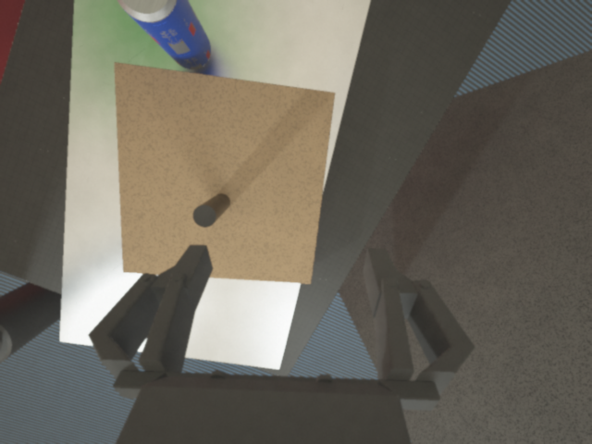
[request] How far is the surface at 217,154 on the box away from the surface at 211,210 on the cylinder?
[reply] approximately 10.5cm
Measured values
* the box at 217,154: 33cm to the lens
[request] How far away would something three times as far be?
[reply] 99cm
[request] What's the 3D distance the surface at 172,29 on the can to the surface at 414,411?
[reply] approximately 71.9cm
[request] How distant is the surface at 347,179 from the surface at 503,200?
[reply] approximately 39.6cm
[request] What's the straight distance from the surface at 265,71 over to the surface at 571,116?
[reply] approximately 59.1cm
